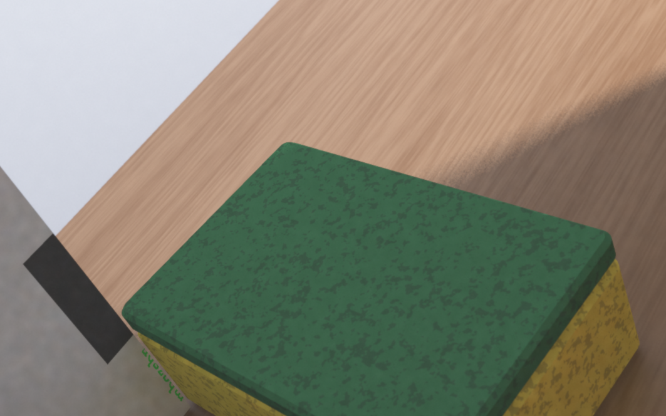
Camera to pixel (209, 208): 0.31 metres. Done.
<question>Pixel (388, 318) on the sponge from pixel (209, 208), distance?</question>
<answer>0.13 metres.</answer>
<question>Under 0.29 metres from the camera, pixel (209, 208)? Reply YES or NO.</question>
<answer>NO.</answer>
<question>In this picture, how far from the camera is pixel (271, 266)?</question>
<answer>0.22 metres.</answer>
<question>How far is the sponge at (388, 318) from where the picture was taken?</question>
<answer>0.2 metres.</answer>
